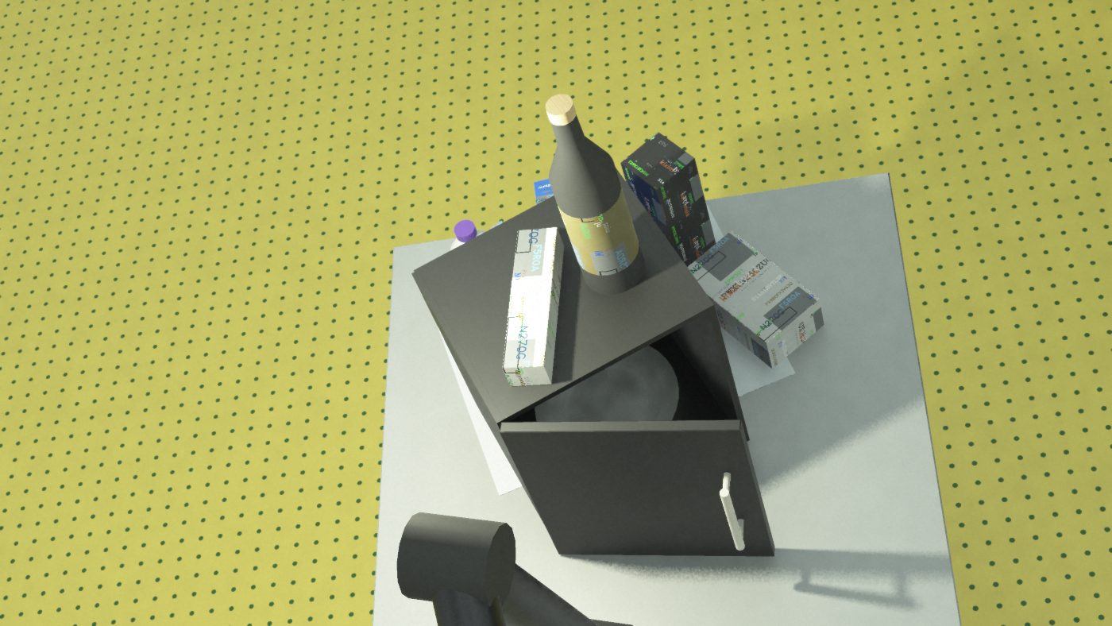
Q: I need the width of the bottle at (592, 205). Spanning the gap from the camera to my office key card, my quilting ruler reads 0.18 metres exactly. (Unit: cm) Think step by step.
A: Distance from the camera ≈ 194.1 cm
Edge pixels: (557, 204), (620, 183)
Span in the image = sqrt((620 - 557)^2 + (204 - 183)^2) = 66 px
Focal length ≈ 1730 px
Real span = distance from the camera * span in the image / focal length = 194.1 * 66 / 1730 = 7.4 cm
